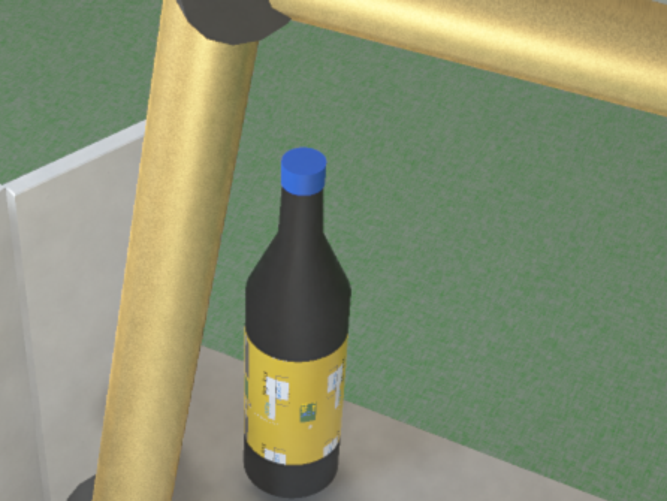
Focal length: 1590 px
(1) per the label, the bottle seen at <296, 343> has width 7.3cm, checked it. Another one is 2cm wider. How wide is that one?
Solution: 9.3cm
